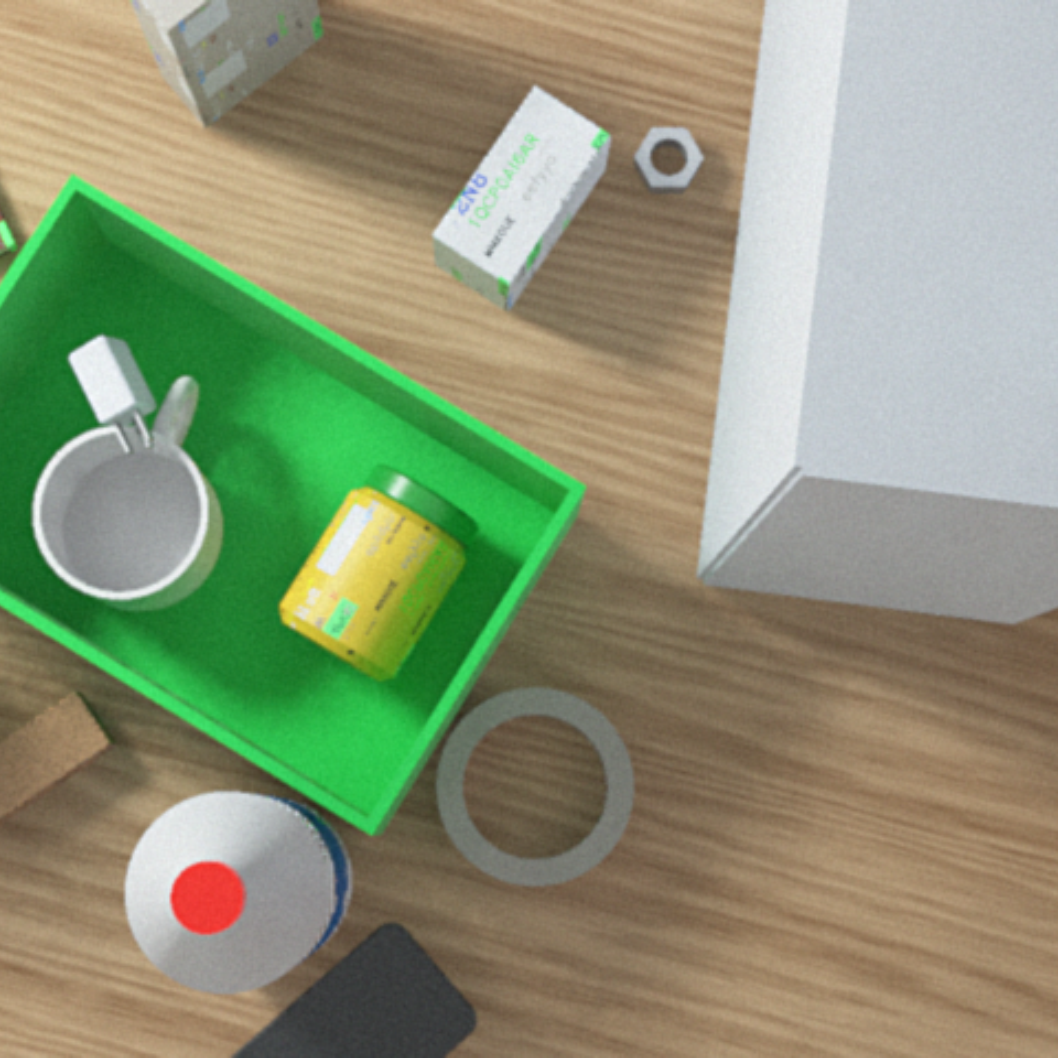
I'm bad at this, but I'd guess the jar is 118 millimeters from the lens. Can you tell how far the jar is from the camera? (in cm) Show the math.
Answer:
Physical span ≈ 6.8 cm
Edge pixels: (325, 536), (437, 606)
Apparent span = sqrt((437 - 325)^2 + (606 - 536)^2) = 132 px
Focal length ≈ 2580 px
Depth = focal length * physical span / apparent span = 2580 * 6.8 / 132 = 132.9 cm
